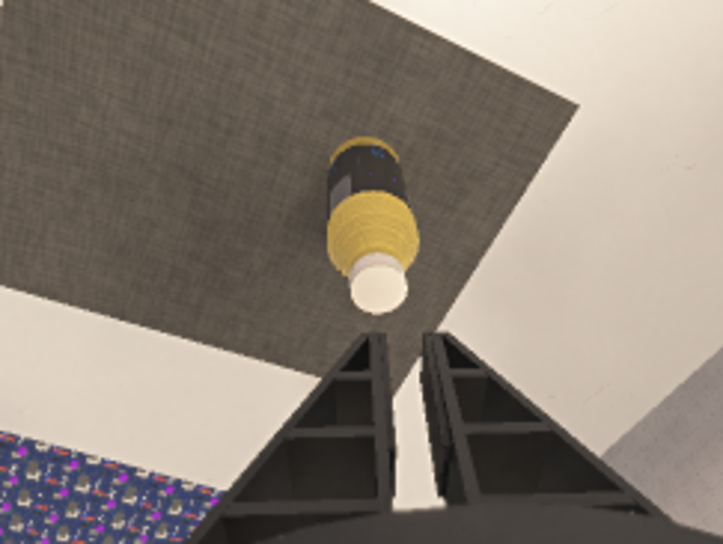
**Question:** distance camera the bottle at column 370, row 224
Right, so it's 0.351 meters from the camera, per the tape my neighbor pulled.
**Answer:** 0.351 meters

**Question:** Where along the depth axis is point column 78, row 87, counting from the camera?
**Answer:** 0.438 meters

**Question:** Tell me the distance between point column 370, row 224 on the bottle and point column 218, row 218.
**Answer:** 0.196 meters

